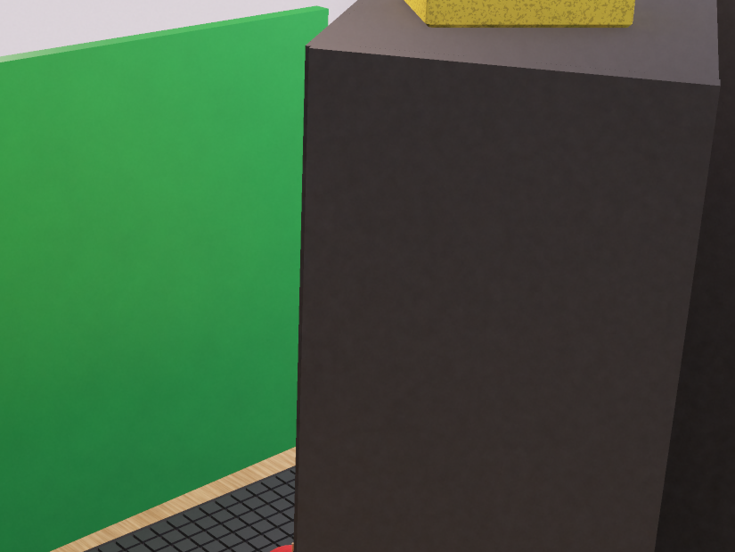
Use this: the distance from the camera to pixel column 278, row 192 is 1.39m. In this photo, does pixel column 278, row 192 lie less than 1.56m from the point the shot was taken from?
yes
